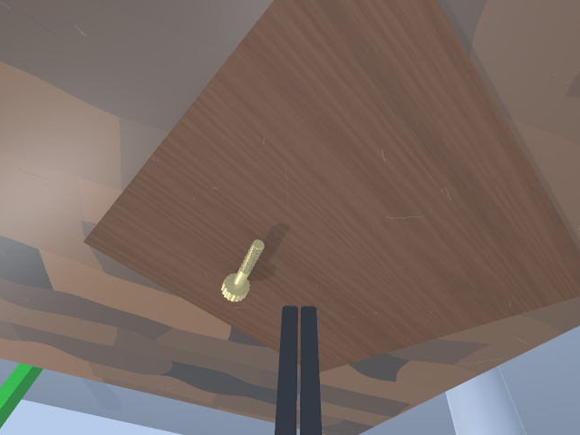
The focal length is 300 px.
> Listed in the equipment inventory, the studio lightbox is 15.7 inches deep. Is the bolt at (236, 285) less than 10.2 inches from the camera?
yes
